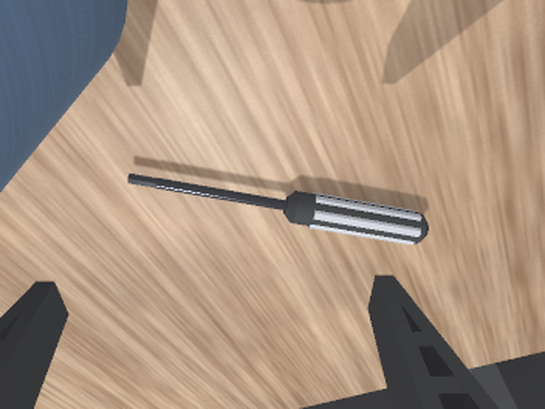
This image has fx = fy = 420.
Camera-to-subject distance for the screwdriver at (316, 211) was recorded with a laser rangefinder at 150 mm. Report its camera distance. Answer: 150 mm.
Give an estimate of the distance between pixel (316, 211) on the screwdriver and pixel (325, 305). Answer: ~70 mm.
